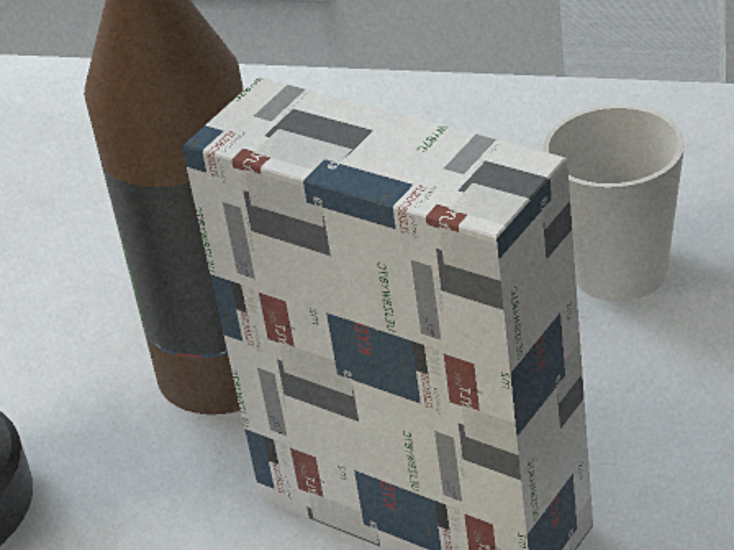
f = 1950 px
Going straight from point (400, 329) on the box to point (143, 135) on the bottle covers 17.1 cm.
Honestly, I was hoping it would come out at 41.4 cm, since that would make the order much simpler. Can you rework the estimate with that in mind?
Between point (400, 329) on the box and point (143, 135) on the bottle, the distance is 17.1 cm.
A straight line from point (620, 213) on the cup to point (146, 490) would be 28.1 cm long.
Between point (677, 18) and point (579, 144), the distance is 153.5 cm.
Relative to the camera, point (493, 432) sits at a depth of 83.3 cm.
